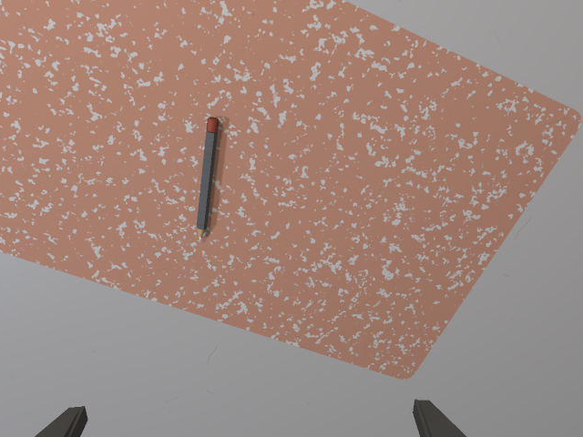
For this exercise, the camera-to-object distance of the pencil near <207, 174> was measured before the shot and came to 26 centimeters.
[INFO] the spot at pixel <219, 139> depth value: 25.8 centimeters
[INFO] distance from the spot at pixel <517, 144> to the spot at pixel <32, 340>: 31.2 centimeters
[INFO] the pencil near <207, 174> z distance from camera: 26 centimeters
